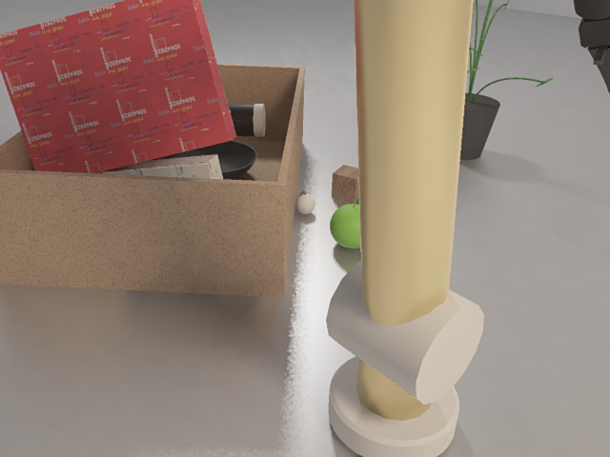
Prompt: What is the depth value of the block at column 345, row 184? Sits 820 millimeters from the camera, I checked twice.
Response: 820 millimeters

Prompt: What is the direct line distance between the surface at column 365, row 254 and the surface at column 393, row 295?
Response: 32 millimeters

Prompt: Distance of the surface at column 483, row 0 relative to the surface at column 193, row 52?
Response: 2330 millimeters

